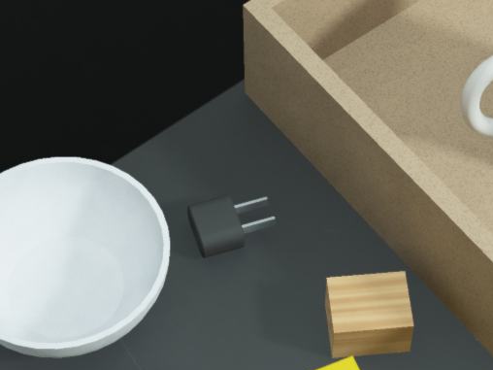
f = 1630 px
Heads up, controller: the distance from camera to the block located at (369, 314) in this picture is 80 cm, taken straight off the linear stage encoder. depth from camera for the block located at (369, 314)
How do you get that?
Distance = 80.0 cm (your figure)
So the depth is 80.0 cm.
